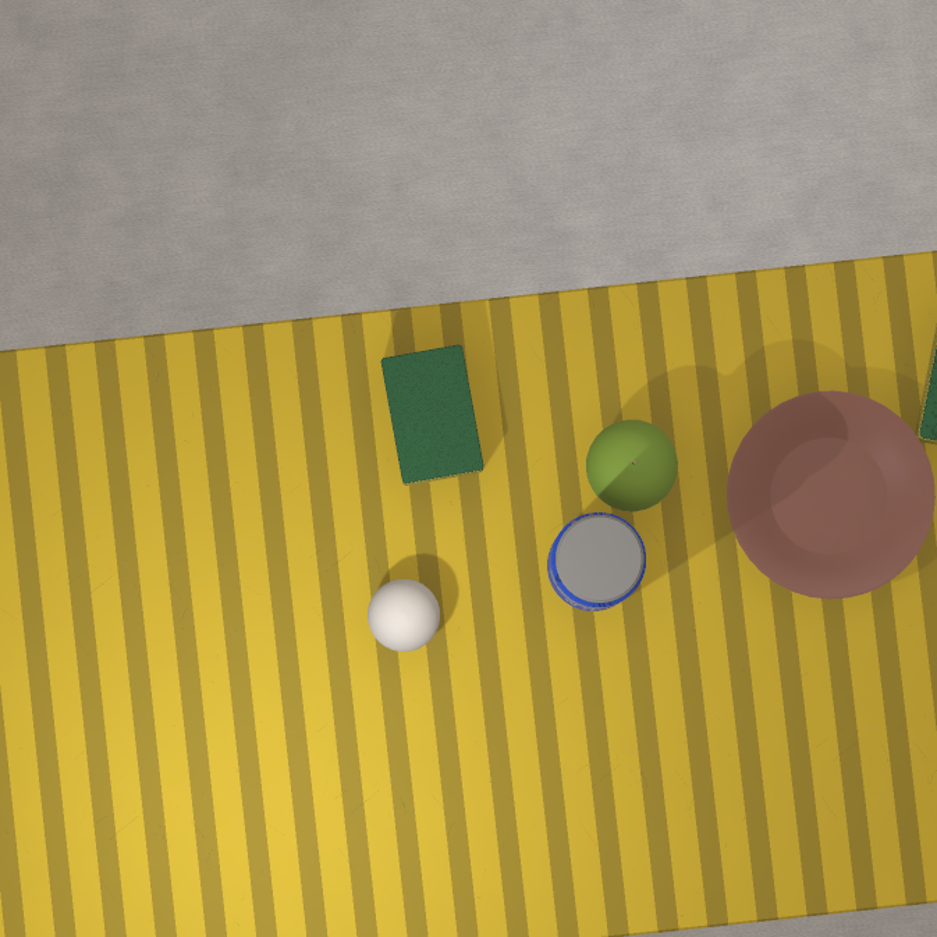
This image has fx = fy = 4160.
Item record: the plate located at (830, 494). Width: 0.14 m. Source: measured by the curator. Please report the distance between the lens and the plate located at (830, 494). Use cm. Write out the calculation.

Physical span ≈ 14.0 cm (from the question)
Endpoints: (727, 494), (934, 494)
Span in the image = 934 − 727 = 207 px
Depth = focal length × physical span ÷ span in the image = 4160 × 14.0 ÷ 207 = 281.4 cm
